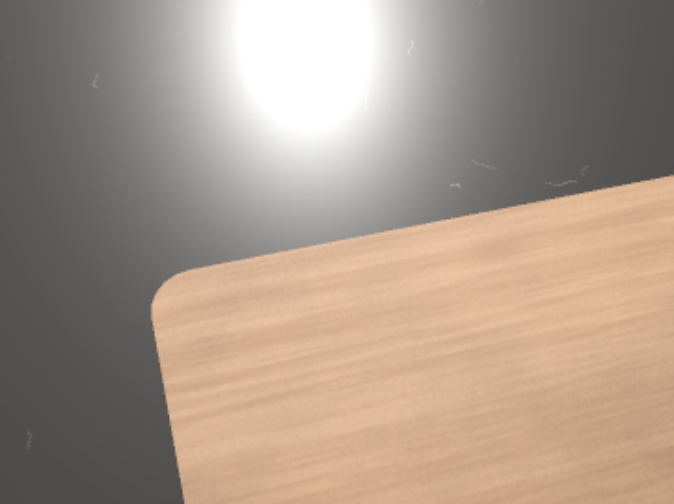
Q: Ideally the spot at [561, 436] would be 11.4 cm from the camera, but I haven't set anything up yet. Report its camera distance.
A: 15.3 cm
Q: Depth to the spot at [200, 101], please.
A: 19.2 cm
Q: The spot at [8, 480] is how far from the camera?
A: 14.8 cm
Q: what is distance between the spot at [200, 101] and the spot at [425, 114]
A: 5.3 cm
